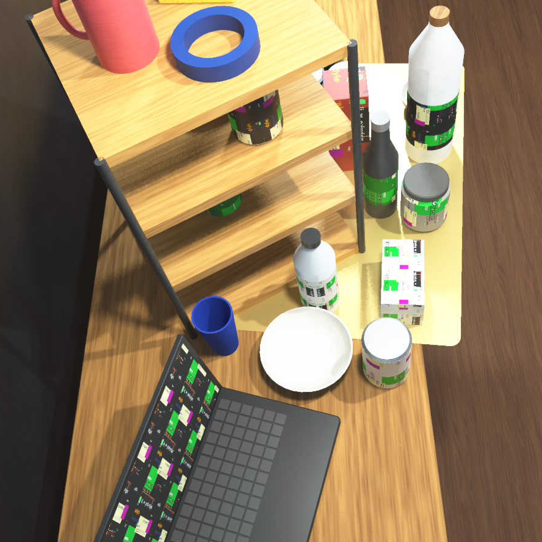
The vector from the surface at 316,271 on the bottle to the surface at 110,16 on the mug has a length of 46.7 cm.
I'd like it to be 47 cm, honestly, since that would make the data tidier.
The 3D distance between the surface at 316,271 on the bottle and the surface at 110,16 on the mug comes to 46.7 cm.
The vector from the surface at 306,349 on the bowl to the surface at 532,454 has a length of 89.4 cm.
